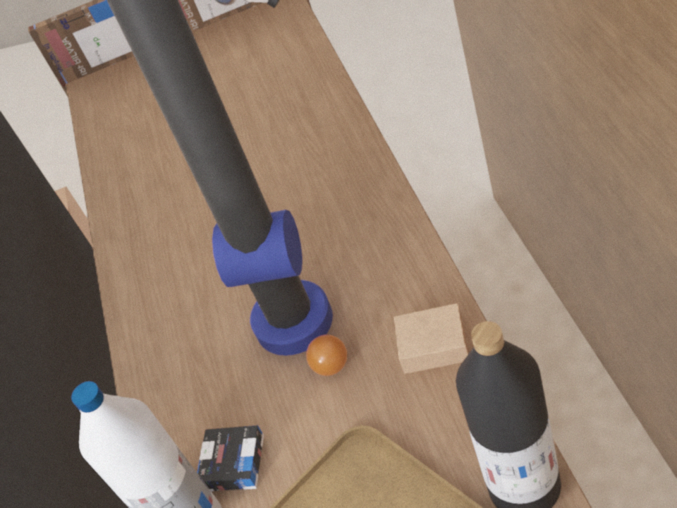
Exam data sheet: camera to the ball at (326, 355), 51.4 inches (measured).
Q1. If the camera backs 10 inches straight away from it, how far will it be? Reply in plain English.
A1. It works out to 61.4 inches.

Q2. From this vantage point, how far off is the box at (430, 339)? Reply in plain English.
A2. The camera is 51.1 inches from the box at (430, 339).

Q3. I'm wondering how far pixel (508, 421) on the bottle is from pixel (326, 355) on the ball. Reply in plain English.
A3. Straight line: 15.1 inches.

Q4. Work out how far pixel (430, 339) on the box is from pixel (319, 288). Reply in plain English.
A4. I get 7.9 inches.

